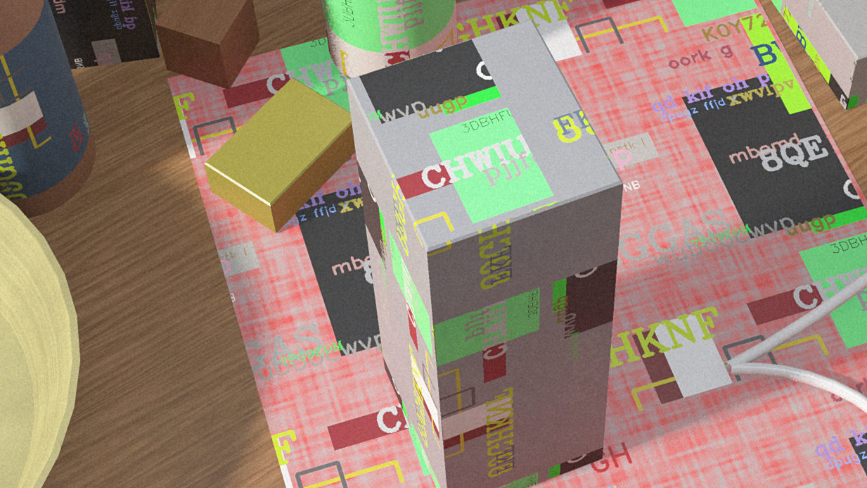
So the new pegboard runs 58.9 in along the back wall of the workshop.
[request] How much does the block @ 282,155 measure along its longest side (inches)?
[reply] About 2.5 in
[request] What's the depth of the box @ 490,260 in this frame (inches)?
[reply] About 22.7 in
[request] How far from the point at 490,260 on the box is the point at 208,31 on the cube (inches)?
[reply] About 11.4 in
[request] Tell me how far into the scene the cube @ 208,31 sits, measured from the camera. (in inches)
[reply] About 32.1 in
